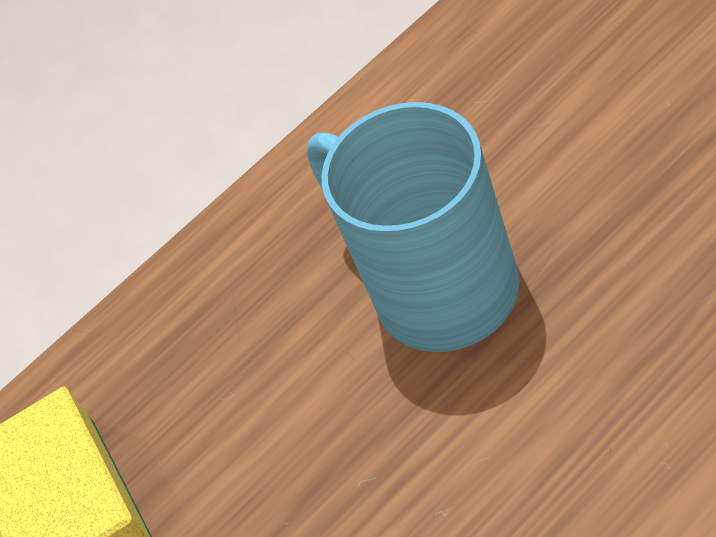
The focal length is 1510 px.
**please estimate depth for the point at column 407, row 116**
70 cm.

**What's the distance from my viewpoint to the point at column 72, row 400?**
73.2 cm.

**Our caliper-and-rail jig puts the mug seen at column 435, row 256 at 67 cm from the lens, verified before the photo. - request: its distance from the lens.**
67 cm.

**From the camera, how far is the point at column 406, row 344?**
73.7 cm.

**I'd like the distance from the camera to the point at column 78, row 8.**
220.2 cm.

